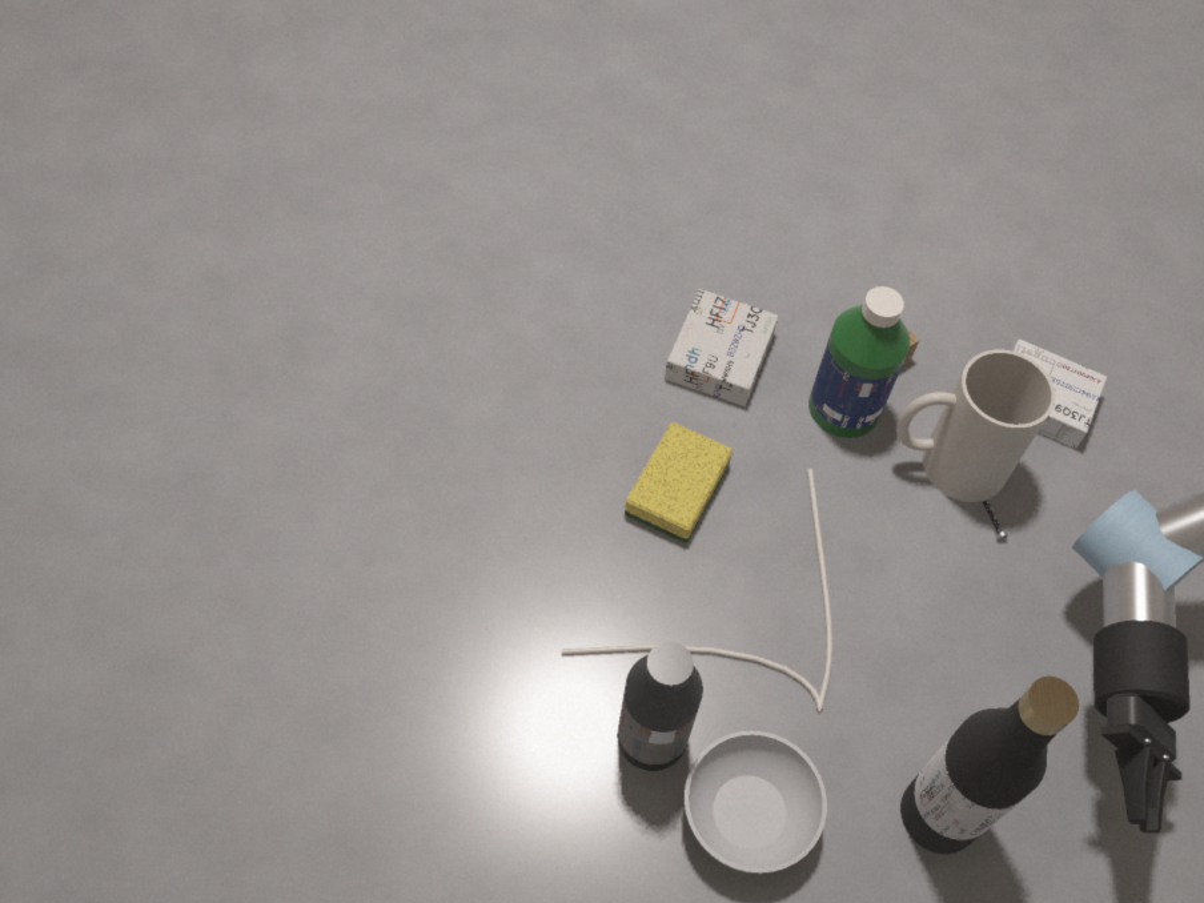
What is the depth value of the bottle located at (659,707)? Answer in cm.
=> 81.2 centimetres
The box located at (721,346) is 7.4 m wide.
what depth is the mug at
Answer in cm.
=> 97.8 centimetres
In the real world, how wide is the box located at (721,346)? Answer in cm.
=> I think there's been a mix-up: it looks like 7.4 centimetres, not 7.4 m.
